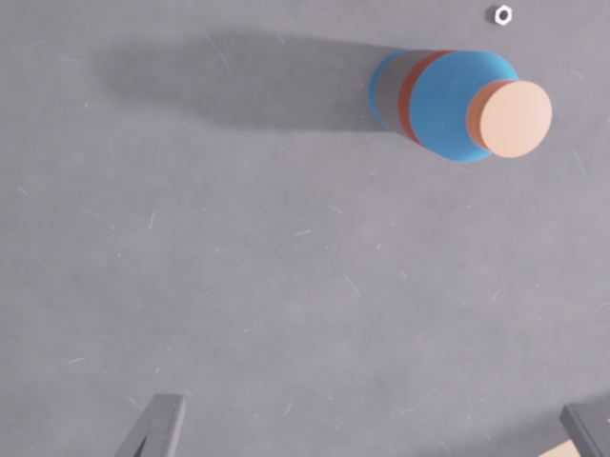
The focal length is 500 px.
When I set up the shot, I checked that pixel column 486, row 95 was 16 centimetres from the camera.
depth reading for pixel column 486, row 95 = 16 centimetres
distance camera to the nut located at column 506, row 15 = 25.1 centimetres
